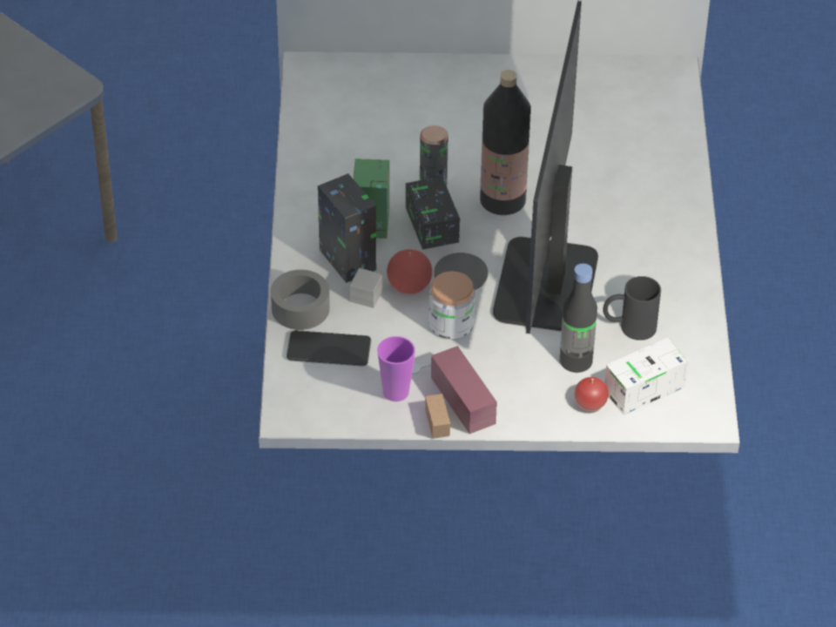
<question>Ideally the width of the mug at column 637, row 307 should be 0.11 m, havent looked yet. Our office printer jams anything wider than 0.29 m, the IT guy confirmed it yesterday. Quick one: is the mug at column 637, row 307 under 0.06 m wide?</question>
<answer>no</answer>
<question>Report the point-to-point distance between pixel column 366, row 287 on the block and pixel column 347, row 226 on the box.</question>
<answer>0.12 m</answer>
